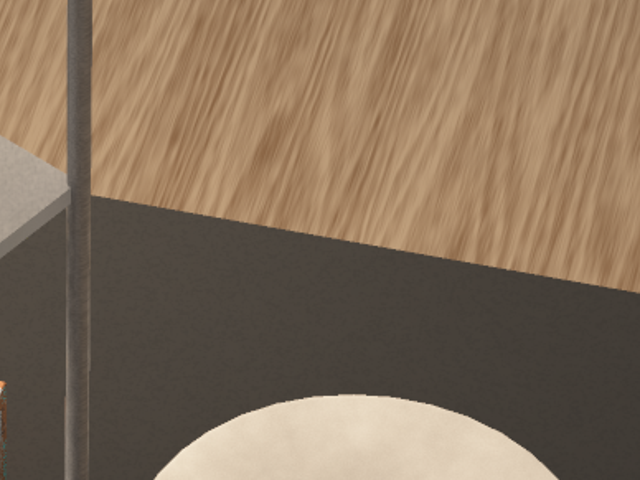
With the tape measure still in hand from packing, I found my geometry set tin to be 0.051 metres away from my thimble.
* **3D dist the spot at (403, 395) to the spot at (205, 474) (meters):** 0.13
